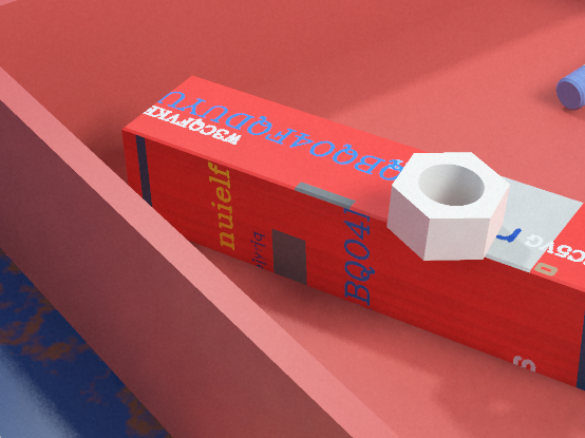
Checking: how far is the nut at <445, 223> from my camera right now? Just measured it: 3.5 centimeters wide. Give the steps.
True span = 3.5 cm, as given
Edges: (390, 199), (504, 213)
Span in pixels = sqrt((504 - 390)^2 + (213 - 199)^2) = 115 px
Focal length ≈ 1480 px
Distance = focal length * true span / span in pixels = 1480 * 3.5 / 115 = 45.0 cm
